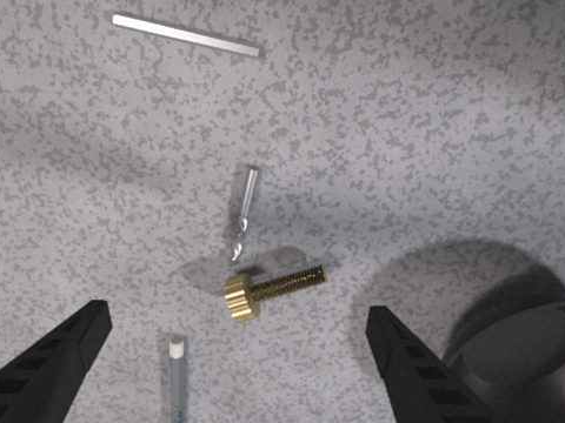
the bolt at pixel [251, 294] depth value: 21.7 cm
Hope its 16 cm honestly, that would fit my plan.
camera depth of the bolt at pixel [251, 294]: 21.7 cm
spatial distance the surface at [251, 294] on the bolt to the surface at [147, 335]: 9.8 cm
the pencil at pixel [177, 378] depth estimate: 26.1 cm
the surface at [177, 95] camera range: 18.6 cm
